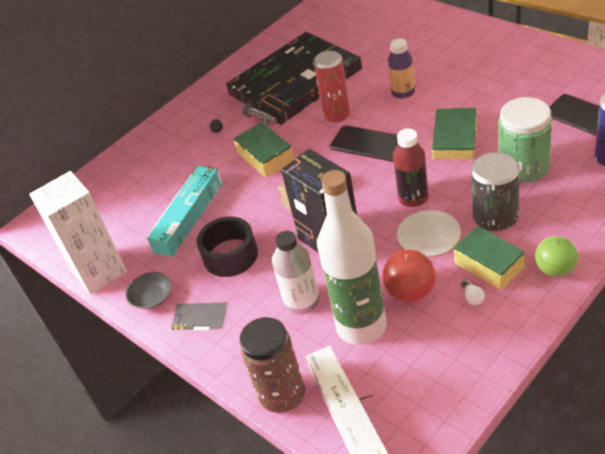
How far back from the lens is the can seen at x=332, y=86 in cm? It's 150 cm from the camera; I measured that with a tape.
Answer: 150 cm
